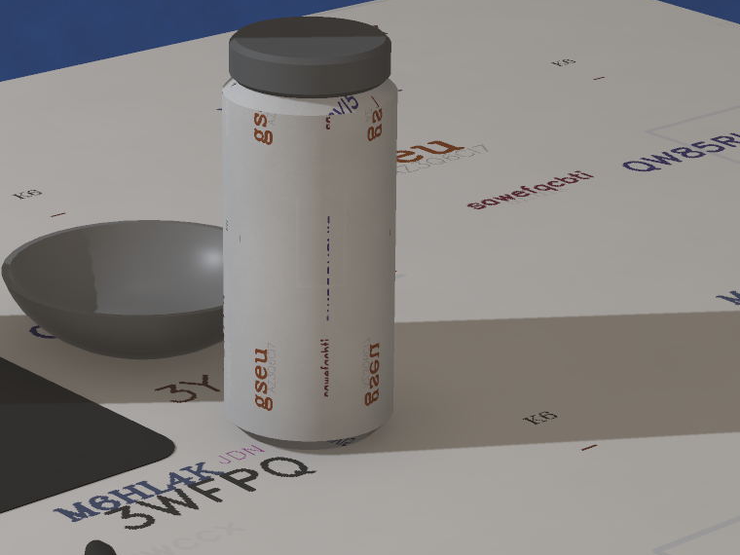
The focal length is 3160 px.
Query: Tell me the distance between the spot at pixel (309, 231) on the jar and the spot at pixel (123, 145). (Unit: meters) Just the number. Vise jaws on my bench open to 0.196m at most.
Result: 0.394
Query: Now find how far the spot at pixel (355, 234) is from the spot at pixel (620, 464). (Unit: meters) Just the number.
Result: 0.131
